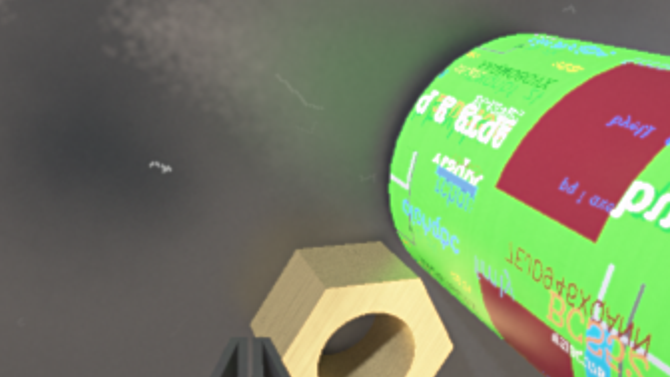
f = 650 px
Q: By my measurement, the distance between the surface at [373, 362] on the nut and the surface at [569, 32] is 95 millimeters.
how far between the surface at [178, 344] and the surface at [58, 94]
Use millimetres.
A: ~66 millimeters
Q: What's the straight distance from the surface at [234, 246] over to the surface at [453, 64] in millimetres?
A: ~65 millimeters
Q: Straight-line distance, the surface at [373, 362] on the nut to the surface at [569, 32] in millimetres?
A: 95 millimeters
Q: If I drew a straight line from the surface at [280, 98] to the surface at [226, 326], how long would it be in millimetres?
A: ~57 millimeters
